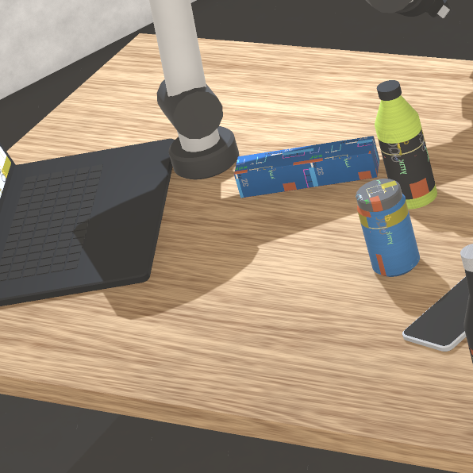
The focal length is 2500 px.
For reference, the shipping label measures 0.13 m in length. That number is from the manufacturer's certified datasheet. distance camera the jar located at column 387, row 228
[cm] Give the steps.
Actual size: about 12.2 cm
Endpoints: (375, 180), (399, 275)
Size in the image = sqrt((399 - 375)^2 + (275 - 180)^2) = 98 px
Distance from the camera = focal length * actual size / size in the image = 2500 * 12.2 / 98 = 311.2 cm
